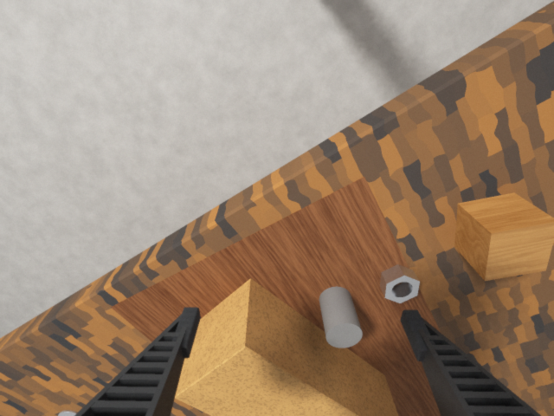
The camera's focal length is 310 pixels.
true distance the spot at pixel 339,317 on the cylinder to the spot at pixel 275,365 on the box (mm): 58
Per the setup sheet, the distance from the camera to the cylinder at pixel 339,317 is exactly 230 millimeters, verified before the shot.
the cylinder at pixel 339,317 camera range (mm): 230
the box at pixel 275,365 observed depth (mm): 206
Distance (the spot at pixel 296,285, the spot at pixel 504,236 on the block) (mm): 147
